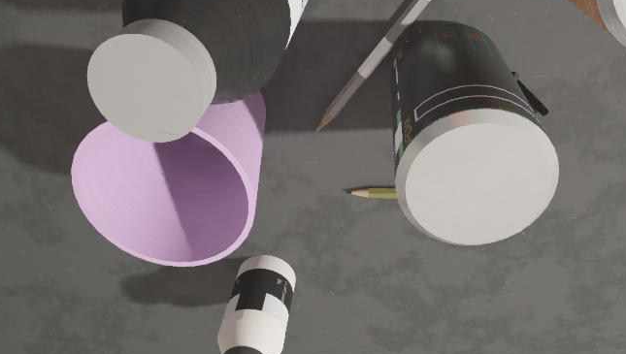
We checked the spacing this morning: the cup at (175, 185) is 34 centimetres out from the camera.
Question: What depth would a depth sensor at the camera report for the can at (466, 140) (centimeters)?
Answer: 21.4 centimetres

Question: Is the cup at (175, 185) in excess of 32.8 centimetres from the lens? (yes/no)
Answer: yes

